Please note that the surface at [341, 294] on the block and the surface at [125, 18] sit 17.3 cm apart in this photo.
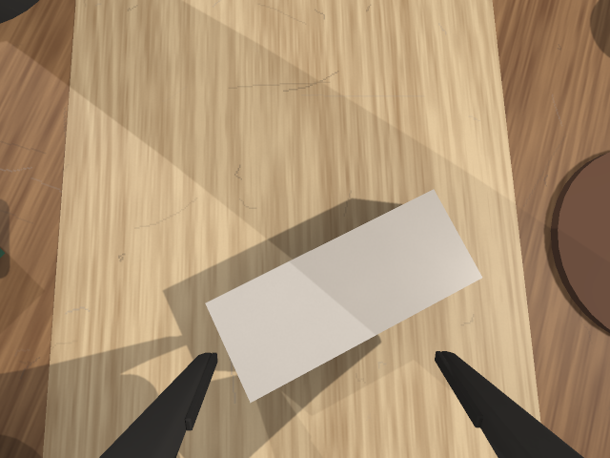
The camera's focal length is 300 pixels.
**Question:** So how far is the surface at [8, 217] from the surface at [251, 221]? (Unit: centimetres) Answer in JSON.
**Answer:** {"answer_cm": 11.3}

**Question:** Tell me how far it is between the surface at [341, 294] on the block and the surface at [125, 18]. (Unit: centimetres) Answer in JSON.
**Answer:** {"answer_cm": 17.3}

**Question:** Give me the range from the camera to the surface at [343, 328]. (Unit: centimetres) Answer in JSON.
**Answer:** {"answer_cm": 10.8}

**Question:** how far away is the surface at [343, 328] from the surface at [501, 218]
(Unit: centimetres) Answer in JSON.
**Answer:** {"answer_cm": 10}

